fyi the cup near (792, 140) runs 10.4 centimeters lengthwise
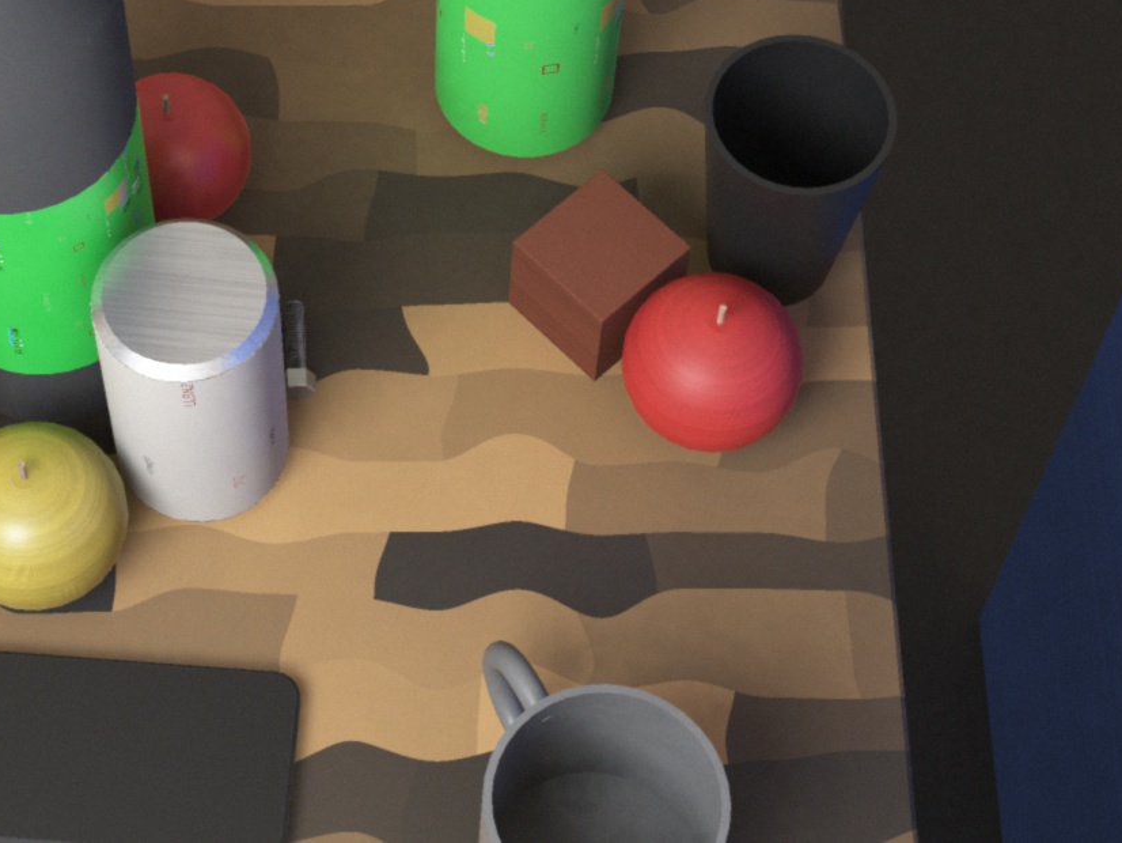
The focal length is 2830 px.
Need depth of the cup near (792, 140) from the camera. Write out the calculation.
Physical span = 10.4 cm (from the question)
Edges: (722, 273), (836, 42)
Apparent span = sqrt((836 - 722)^2 + (273 - 42)^2) = 258 px
Distance = focal length * physical span / apparent span = 2830 * 10.4 / 258 = 114.1 cm
